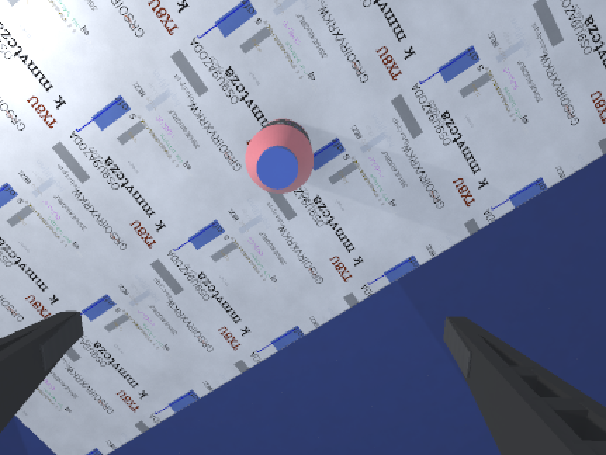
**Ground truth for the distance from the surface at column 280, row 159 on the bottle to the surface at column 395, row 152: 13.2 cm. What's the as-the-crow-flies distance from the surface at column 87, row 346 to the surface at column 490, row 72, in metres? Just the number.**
0.392

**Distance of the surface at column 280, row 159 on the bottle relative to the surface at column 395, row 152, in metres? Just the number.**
0.132

